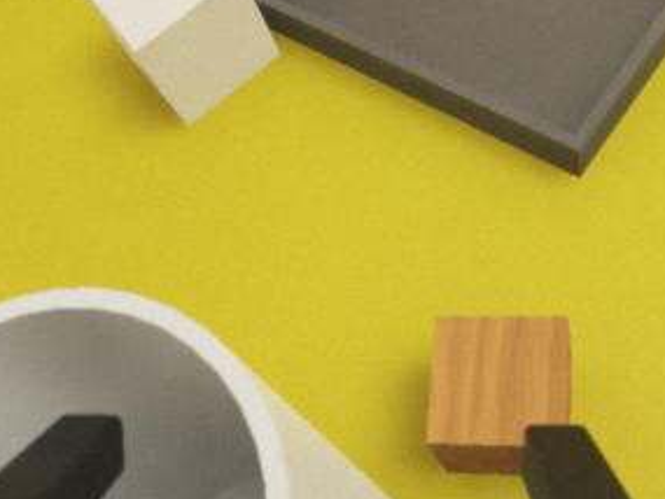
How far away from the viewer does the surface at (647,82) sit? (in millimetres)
Somewhere near 251 mm.
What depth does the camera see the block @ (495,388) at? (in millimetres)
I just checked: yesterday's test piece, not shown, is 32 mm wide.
The camera is 193 mm from the block @ (495,388).
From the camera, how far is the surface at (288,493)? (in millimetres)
Its depth is about 112 mm.
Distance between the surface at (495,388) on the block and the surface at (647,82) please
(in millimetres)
Approximately 108 mm.
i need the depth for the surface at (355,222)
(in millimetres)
About 256 mm from the camera.
